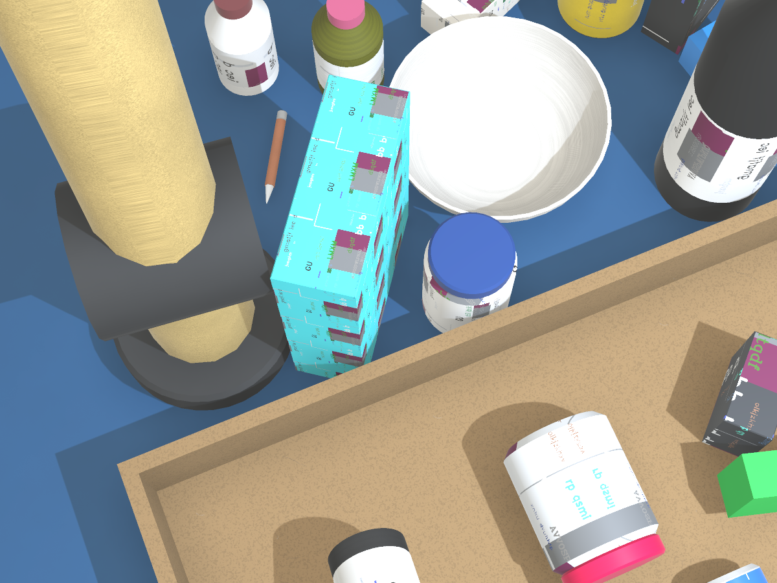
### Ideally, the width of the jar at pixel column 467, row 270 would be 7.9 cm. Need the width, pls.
6.9 cm or so.

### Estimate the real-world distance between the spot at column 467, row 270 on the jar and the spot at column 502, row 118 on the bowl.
Roughly 21.1 cm.

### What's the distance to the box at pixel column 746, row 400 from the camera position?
Approximately 93.6 cm.

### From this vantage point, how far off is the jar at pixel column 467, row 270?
It's about 93.3 cm away.

